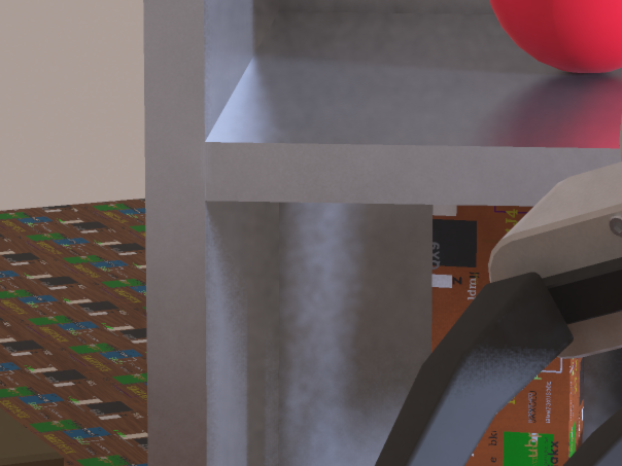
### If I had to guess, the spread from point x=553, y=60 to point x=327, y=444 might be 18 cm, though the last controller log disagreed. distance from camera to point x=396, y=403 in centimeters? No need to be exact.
120

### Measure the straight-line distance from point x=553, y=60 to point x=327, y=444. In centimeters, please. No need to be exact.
24

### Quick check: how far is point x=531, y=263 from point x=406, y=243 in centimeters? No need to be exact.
52

